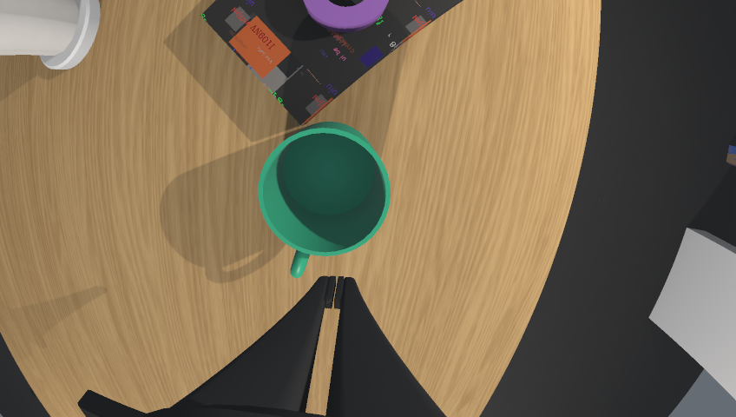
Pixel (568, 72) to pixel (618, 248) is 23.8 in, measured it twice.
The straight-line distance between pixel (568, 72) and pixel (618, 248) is 23.8 in.
